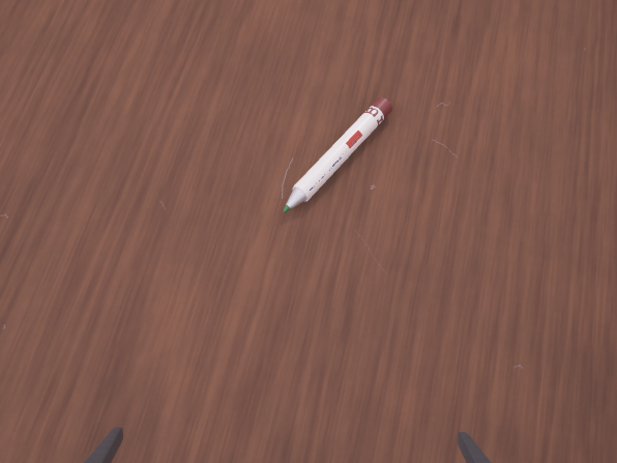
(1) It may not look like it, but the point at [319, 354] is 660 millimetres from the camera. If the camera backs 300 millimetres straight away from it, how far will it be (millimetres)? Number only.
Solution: 960
